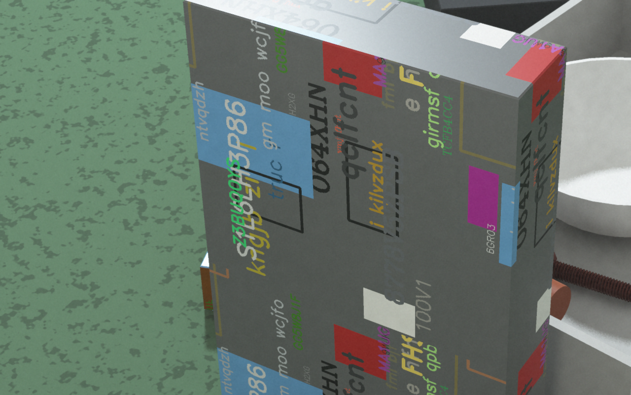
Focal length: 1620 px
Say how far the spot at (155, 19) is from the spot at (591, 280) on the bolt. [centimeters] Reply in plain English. approx 49 centimeters
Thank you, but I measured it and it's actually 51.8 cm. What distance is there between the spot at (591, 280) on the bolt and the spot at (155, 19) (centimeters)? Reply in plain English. Straight line: 51.8 centimeters.
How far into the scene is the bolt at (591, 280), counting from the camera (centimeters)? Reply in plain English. 110.9 centimeters from the camera.
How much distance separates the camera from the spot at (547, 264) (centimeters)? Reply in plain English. The depth is 89 centimeters.
